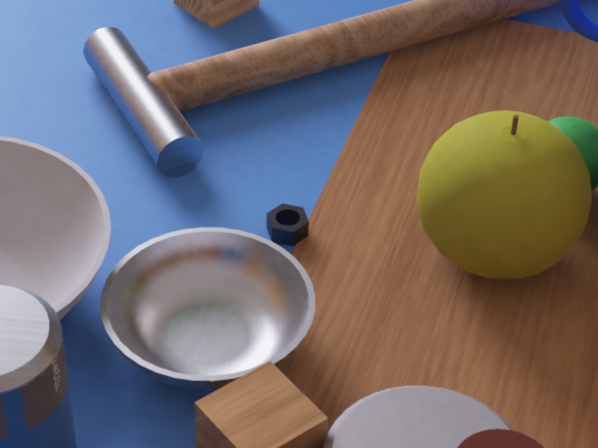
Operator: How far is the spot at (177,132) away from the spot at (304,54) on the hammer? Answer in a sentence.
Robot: Measured in 3D, the distance from the spot at (304,54) on the hammer to the spot at (177,132) is 10.4 cm.
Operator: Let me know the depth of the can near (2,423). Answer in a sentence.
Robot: The scene depth at the can near (2,423) is 49.6 cm.
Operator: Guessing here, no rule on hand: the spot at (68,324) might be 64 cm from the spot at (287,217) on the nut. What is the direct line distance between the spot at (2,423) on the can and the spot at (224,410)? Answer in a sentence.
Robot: Going straight from the spot at (2,423) on the can to the spot at (224,410) covers 12.6 cm.
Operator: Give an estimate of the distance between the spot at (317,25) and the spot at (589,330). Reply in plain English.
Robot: Straight-line distance, the spot at (317,25) to the spot at (589,330): 28.1 cm.
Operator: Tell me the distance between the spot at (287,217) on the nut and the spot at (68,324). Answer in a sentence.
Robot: As the crow flies, the spot at (287,217) on the nut to the spot at (68,324) is 12.8 cm.
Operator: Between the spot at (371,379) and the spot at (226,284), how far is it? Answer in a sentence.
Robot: The spot at (226,284) and the spot at (371,379) are 8.7 cm apart.
